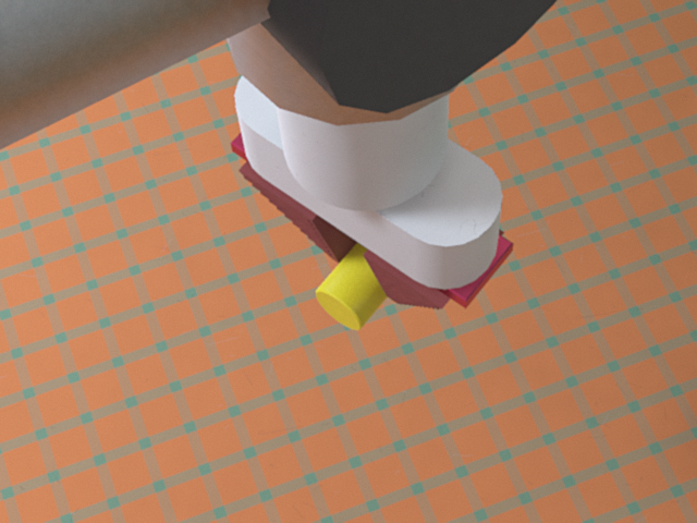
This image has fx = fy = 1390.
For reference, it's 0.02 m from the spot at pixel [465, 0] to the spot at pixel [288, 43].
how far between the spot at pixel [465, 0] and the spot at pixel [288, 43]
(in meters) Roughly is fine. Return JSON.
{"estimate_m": 0.02}
